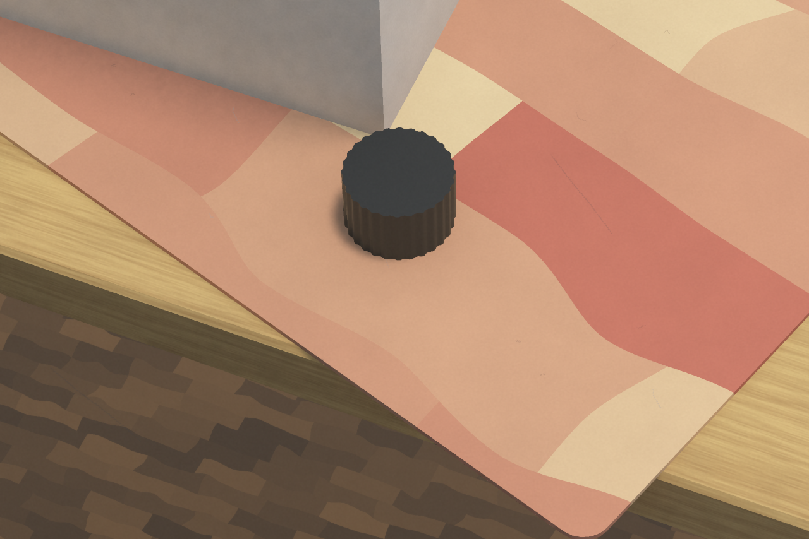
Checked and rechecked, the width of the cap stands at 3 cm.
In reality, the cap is 3 cm wide.
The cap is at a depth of 75 cm.
